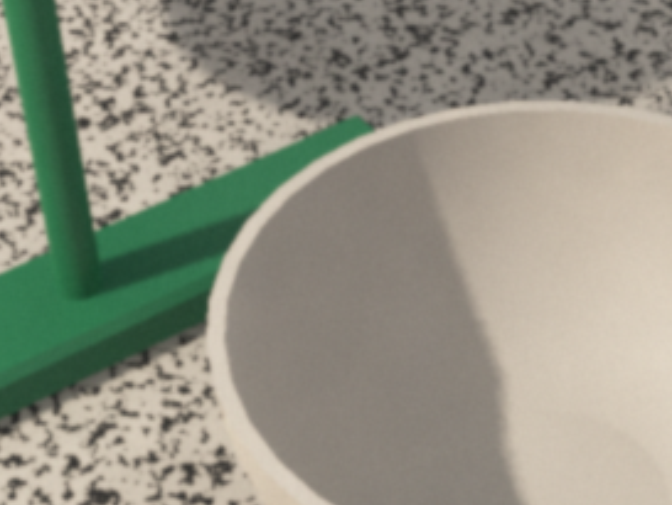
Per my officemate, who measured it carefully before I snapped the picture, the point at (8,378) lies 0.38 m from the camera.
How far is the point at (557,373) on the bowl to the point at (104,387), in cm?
9.2
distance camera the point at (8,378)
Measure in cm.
38
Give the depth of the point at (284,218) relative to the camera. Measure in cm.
35.4
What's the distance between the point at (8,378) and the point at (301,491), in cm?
10
